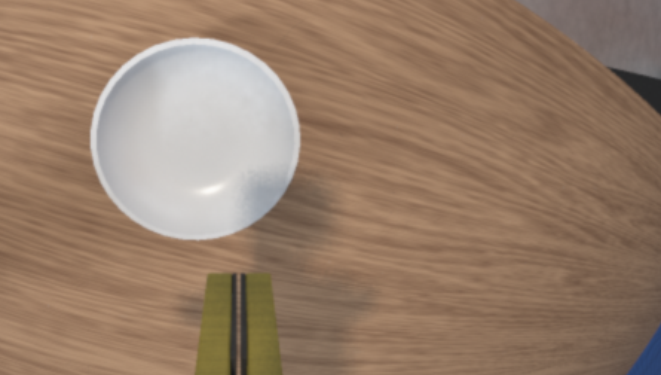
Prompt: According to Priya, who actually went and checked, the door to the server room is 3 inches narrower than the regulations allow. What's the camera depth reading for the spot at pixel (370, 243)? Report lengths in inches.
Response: 11.3 inches.

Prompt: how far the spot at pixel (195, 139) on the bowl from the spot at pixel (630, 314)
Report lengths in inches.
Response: 26.1 inches.

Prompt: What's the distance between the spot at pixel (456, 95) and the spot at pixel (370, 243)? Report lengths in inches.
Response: 4.5 inches.

